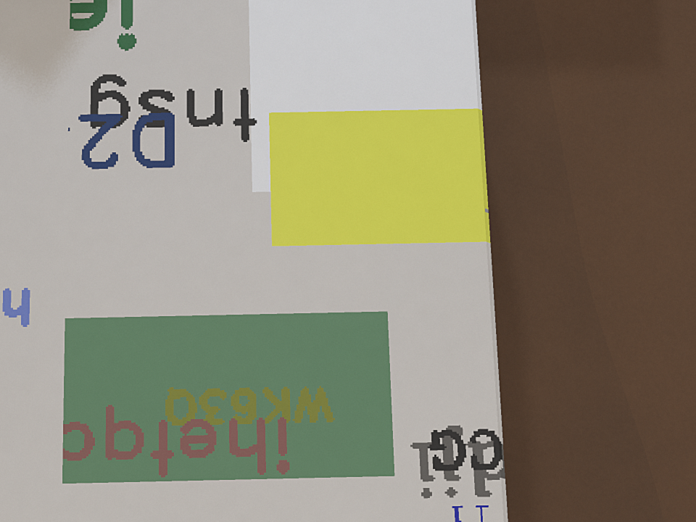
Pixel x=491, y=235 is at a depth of 42.6 centimetres.
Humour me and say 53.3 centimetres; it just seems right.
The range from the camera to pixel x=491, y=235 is 42.6 centimetres.
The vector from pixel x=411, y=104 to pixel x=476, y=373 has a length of 5.3 centimetres.
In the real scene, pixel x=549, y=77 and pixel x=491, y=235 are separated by 3.8 centimetres, point to point.
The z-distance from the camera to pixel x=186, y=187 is 38.5 centimetres.
